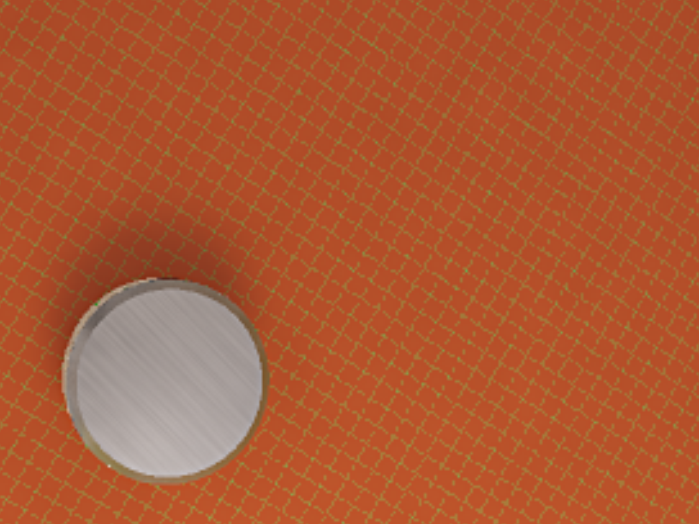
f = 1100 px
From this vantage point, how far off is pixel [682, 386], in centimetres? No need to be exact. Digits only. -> 55
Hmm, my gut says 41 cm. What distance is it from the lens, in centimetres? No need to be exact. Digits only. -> 55
